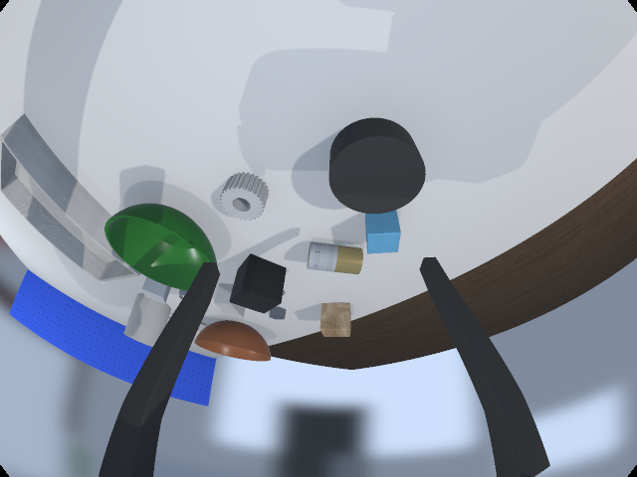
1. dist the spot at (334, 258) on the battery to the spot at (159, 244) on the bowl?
203mm.
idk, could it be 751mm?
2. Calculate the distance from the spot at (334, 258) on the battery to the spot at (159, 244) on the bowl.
203mm.
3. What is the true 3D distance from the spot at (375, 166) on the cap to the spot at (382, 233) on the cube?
62mm.
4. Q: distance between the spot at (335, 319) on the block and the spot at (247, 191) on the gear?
236mm.
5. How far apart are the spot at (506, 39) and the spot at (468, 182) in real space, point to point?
113mm.
